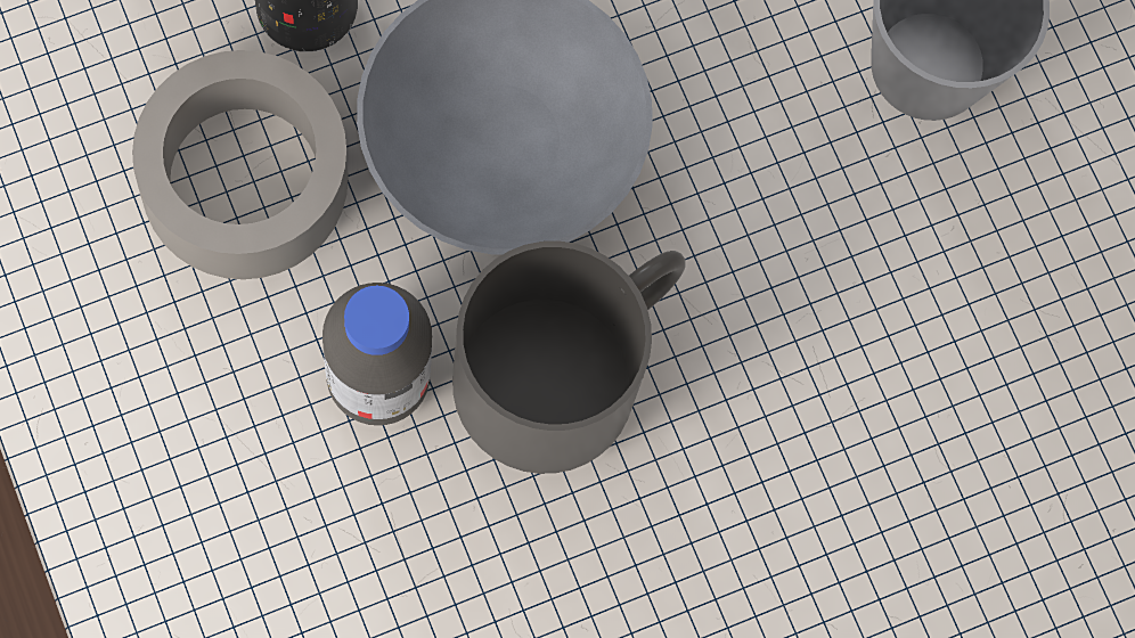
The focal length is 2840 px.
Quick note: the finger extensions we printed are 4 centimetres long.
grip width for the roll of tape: 10 centimetres
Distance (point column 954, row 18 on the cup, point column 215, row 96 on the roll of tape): 39 centimetres
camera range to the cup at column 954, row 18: 148 centimetres
